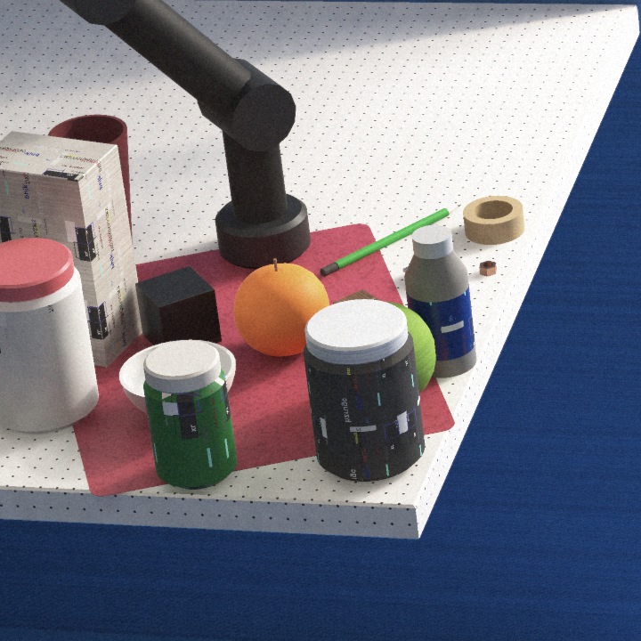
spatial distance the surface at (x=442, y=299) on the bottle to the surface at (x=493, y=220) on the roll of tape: 22 centimeters
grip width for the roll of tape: 5 centimeters
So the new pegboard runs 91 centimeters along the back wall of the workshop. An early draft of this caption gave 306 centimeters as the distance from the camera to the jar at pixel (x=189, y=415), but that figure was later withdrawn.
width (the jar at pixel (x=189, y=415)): 6 centimeters
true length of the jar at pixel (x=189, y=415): 11 centimeters
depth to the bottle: 306 centimeters
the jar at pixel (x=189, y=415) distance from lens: 296 centimeters
